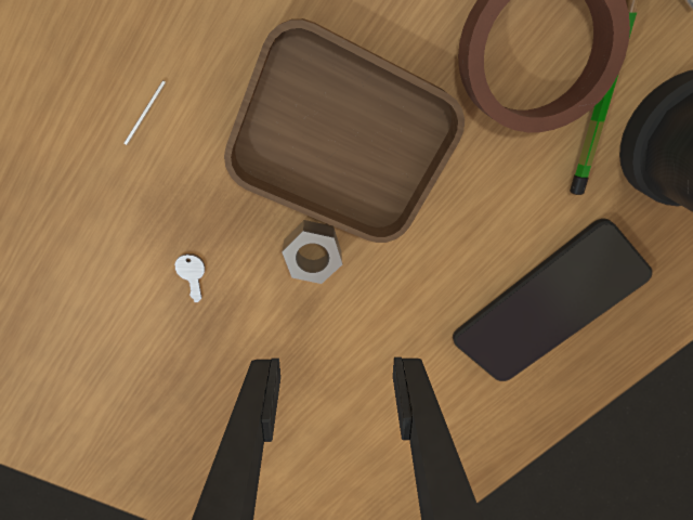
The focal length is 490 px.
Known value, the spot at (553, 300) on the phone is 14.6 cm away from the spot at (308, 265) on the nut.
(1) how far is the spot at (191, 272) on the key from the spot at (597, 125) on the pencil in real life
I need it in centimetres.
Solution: Around 22.4 cm
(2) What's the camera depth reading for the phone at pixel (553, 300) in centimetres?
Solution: Around 28.6 cm
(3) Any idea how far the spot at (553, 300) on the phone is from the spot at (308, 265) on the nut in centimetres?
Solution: 14.6 cm
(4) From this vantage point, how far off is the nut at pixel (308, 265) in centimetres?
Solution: Around 26.6 cm
